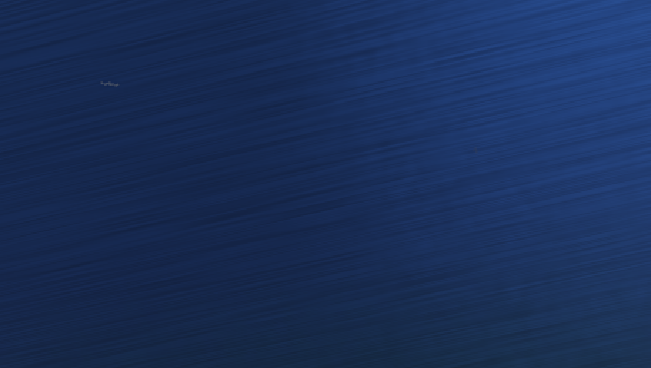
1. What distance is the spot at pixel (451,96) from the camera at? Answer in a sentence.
It's roughly 254 mm from the lens.
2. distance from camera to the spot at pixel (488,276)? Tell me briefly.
297 mm from the camera.
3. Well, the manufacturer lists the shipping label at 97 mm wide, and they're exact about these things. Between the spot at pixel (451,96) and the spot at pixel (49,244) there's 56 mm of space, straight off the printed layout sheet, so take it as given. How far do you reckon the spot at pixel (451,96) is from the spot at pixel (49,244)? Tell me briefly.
Based on your figure, 56 mm.
